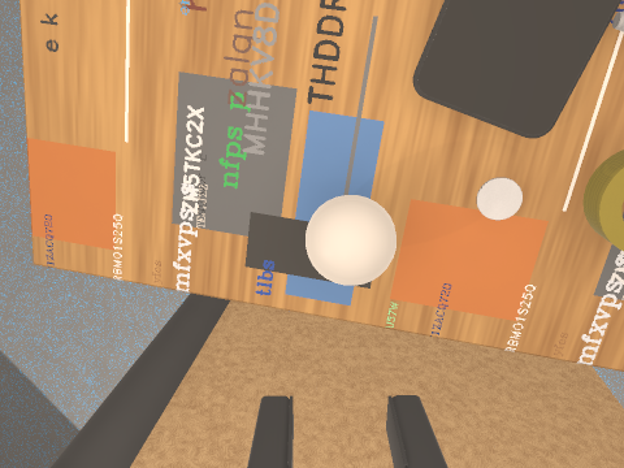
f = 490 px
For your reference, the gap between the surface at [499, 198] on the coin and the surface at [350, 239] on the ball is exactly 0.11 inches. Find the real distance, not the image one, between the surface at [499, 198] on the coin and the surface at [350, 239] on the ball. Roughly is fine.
That 0.11 inches doesn't fit this picture. I'd estimate 3 inches.
